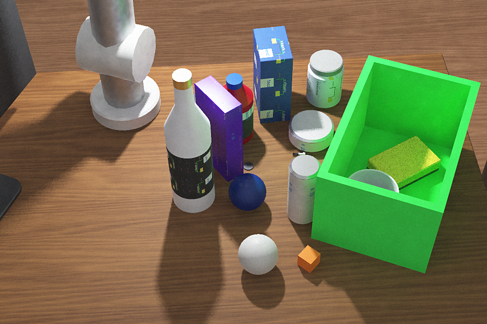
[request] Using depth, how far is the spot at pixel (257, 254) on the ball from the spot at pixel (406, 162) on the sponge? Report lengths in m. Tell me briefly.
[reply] ~0.35 m
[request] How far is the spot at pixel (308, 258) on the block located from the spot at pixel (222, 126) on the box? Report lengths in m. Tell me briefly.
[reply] It comes to 0.27 m.
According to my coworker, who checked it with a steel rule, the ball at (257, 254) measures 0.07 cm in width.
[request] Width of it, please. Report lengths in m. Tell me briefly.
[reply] About 0.07 m, going by the photo. Is 0.07 cm a typo?
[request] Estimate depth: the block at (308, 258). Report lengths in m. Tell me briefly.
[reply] That's 1.3 m.
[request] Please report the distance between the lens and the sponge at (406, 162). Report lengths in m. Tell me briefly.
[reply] It's about 1.43 m away.
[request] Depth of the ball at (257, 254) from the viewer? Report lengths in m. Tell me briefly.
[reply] 1.27 m or so.
